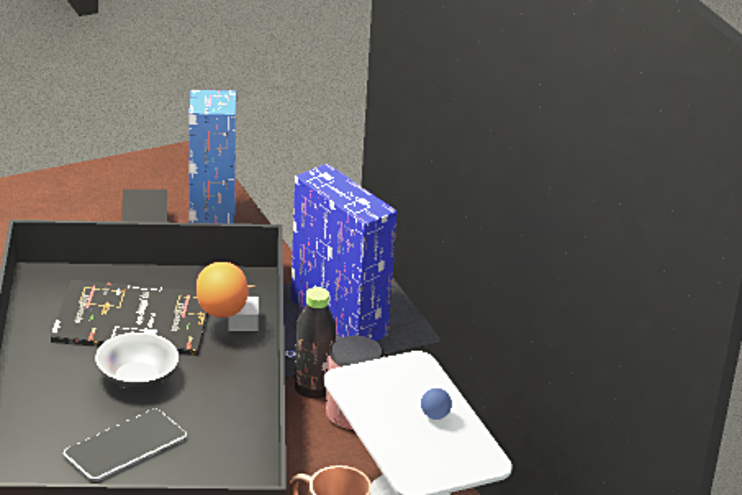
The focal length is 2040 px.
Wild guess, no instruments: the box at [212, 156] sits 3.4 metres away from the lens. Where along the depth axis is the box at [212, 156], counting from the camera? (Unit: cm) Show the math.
Physical size: about 20.1 cm
Endpoints: (212, 90), (212, 222)
Apparent size = 222 - 90 = 132 px
Distance from the camera = focal length * physical size / apparent size = 2040 * 20.1 / 132 = 310.6 cm
